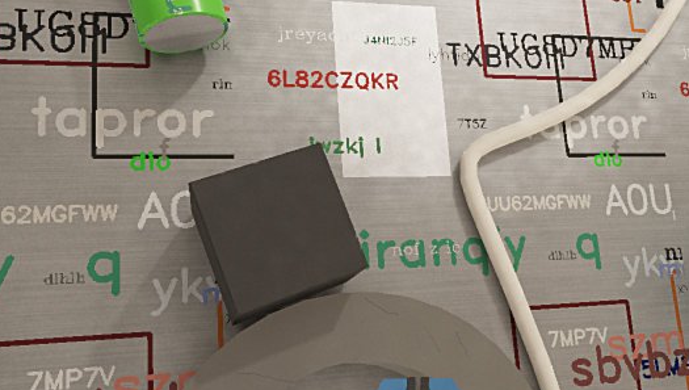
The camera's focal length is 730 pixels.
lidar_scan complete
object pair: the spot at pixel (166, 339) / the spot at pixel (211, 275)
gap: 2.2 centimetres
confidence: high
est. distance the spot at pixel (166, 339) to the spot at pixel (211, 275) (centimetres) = 2.2
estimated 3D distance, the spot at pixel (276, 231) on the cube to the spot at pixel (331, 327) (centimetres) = 3.1
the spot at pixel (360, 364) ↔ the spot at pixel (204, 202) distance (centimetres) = 7.1
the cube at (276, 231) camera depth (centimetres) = 18.9
